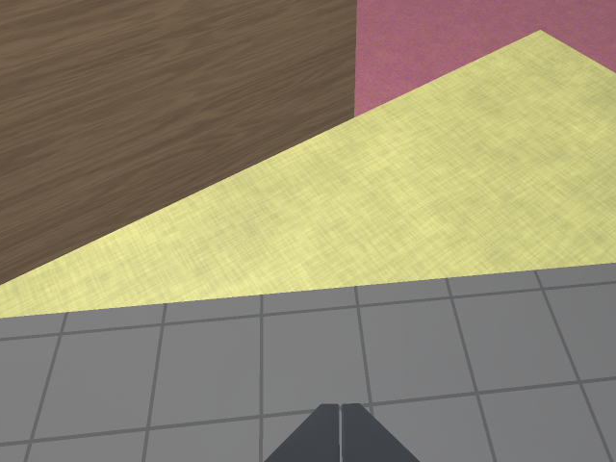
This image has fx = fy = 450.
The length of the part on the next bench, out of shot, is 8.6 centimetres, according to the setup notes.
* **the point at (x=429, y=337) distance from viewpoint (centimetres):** 21.2
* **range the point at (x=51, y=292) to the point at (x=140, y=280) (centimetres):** 4.3
